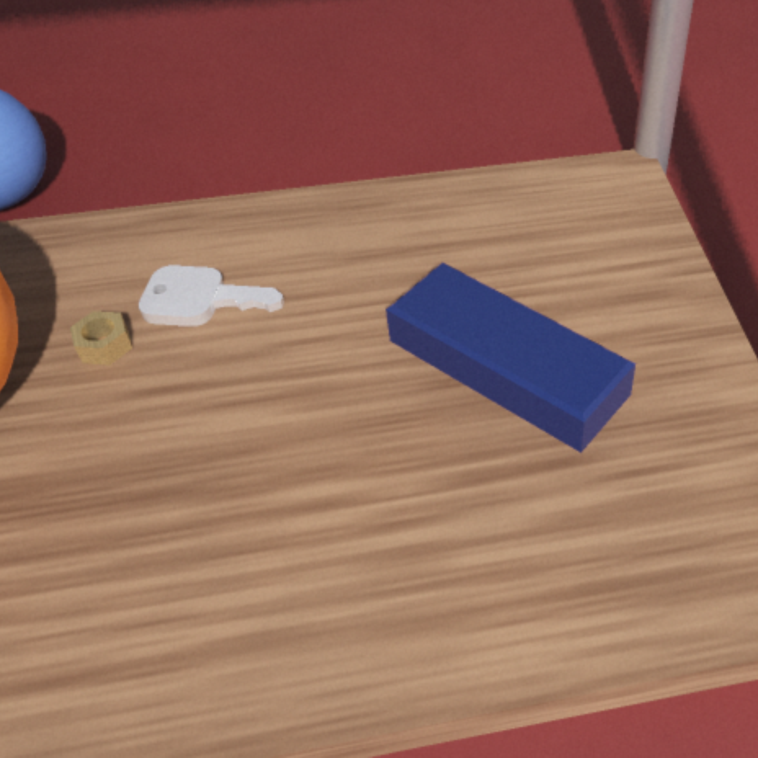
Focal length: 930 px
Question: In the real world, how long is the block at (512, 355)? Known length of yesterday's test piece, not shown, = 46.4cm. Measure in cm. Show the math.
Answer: Distance from the camera ~ 23.5 cm
Edge pixels: (408, 291), (615, 412)
Apparent size = sqrt((615 - 408)**2 + (412 - 291)**2) = 240 px
Actual size = distance from the camera * apparent size / focal length = 23.5 * 240 / 930 = 6.1 cm
